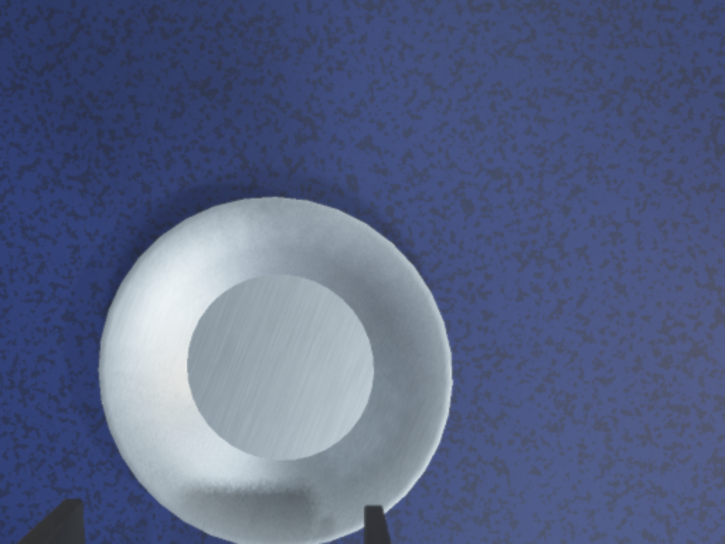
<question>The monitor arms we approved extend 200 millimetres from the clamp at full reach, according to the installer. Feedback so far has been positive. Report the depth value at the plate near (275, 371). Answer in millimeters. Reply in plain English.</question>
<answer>Seen from the camera, the plate near (275, 371) lies at a depth of 267 millimetres.</answer>
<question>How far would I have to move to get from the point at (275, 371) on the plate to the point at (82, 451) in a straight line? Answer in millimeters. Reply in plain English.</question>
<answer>The direct distance between the point at (275, 371) on the plate and the point at (82, 451) works out to 99 millimetres.</answer>
